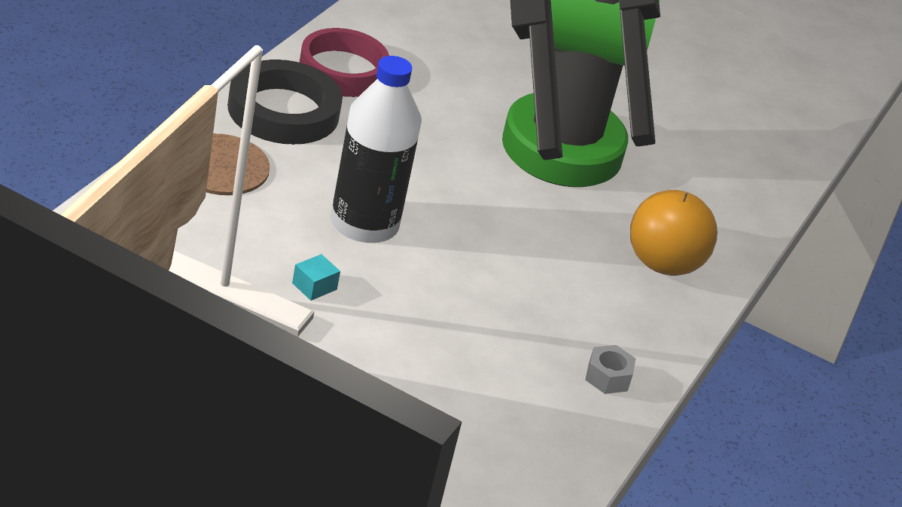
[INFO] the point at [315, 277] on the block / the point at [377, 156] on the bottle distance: 0.4 feet
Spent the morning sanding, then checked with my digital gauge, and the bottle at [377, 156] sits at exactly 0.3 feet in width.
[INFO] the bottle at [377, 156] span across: 0.3 feet
